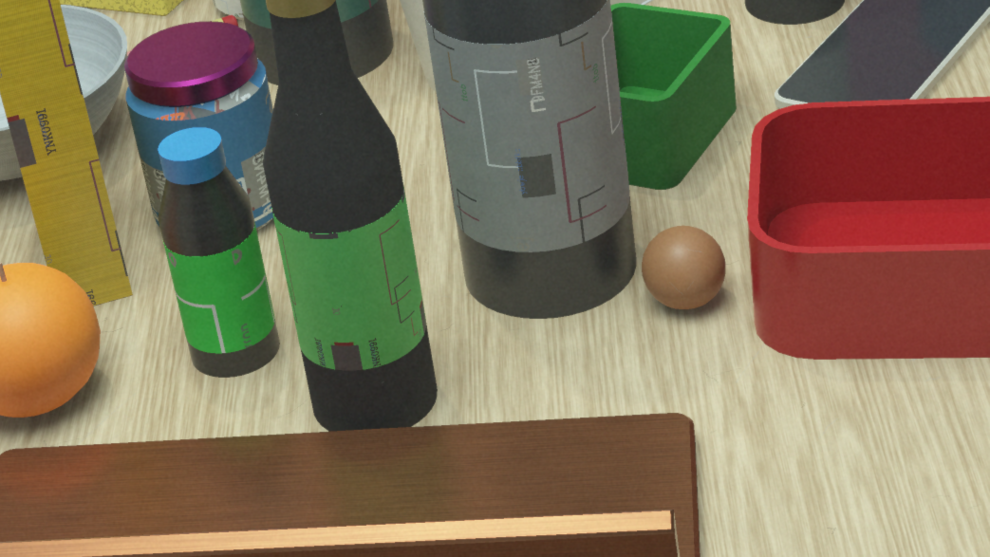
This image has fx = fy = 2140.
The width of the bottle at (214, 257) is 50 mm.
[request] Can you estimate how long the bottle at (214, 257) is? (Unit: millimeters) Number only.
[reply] 145
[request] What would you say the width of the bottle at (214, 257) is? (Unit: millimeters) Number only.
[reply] 50
